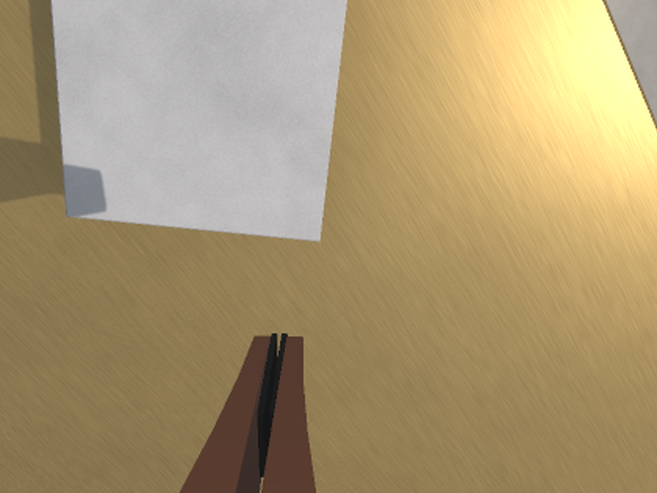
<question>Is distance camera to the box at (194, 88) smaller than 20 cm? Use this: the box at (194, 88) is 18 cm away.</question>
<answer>Yes.</answer>
